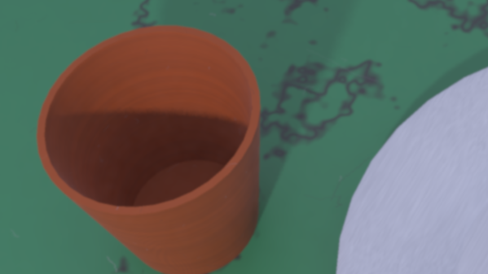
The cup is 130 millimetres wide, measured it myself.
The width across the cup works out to 130 millimetres.
